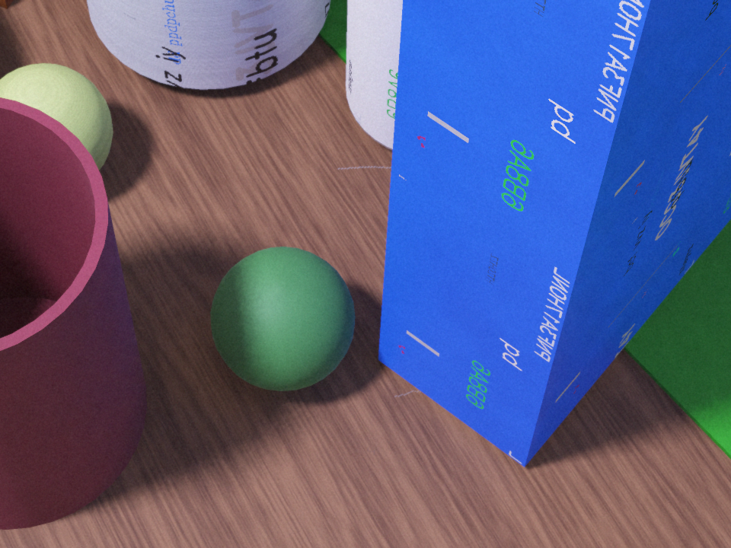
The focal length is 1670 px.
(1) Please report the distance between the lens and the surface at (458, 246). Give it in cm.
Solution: 40.4cm
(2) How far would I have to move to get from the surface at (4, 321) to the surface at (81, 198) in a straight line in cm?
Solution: 8.2cm
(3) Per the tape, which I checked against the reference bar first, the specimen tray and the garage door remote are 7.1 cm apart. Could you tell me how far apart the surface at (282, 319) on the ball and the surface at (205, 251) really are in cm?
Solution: 6.3cm
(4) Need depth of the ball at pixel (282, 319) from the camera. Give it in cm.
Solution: 45.3cm
